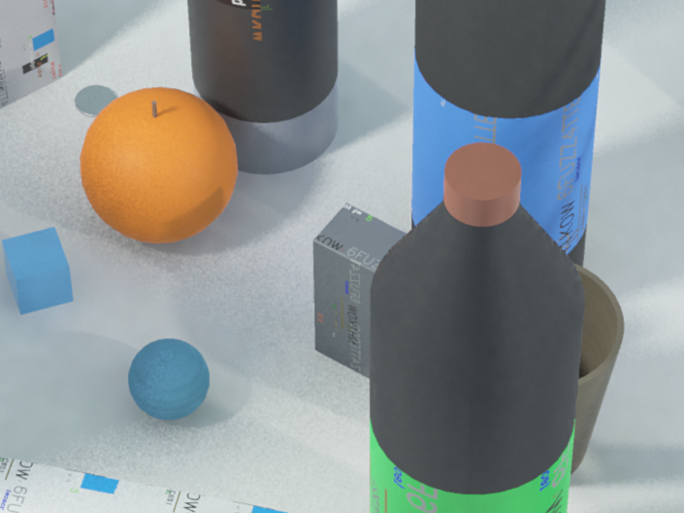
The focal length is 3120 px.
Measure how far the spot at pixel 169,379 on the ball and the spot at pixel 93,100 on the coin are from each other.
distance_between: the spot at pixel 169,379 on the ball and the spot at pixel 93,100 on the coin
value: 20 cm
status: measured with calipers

20 cm

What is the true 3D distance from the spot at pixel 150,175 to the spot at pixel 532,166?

18 cm

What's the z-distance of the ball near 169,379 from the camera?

136 cm

